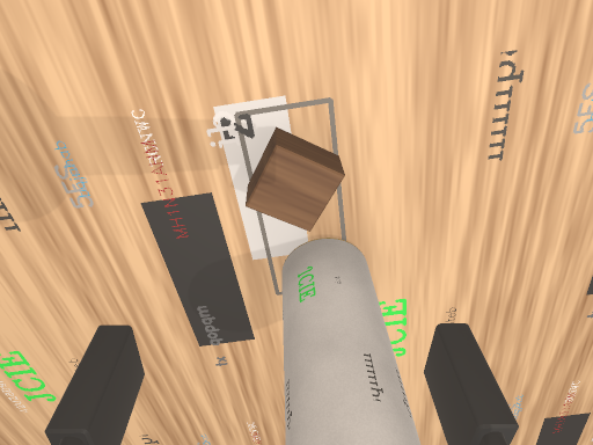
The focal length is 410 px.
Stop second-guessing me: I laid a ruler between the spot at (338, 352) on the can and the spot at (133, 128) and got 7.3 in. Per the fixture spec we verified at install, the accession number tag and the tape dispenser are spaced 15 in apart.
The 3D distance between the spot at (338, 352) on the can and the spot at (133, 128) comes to 7.3 in.
